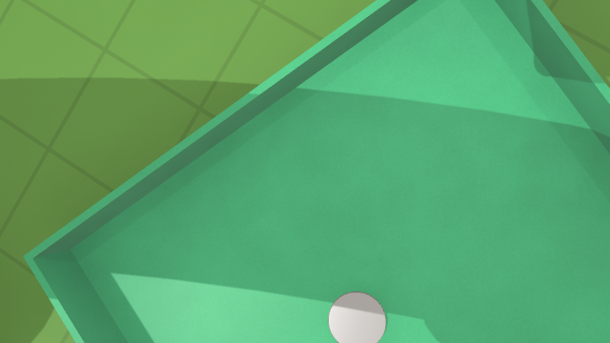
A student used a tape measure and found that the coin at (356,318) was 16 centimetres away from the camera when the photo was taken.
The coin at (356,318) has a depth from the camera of 16 centimetres.
